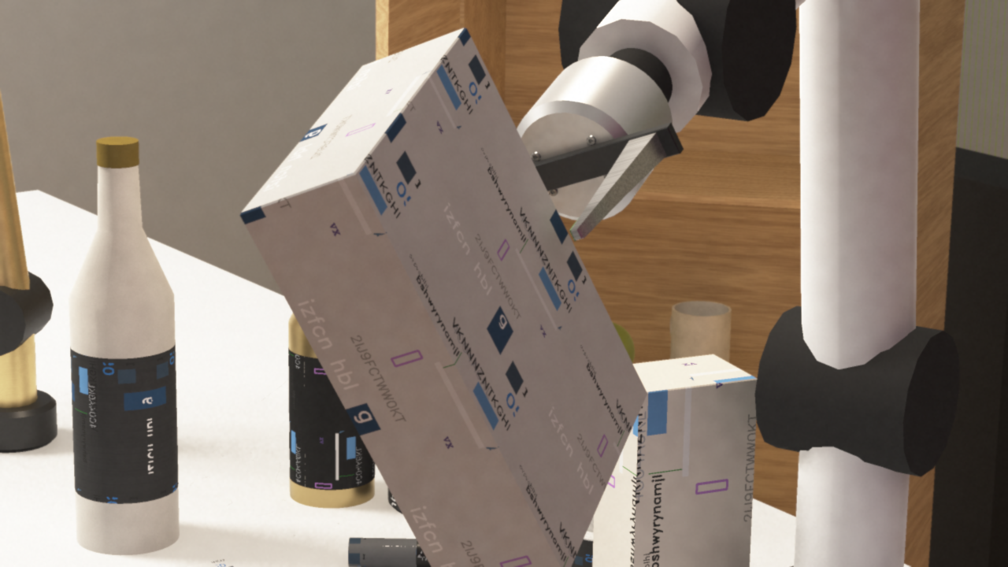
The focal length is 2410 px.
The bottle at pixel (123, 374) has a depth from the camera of 68 inches.
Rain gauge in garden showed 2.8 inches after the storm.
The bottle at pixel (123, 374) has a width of 2.9 inches.
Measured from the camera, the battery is 68.4 inches away.
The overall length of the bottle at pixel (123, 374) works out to 12.1 inches.
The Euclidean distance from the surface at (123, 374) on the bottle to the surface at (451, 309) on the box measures 28.4 inches.
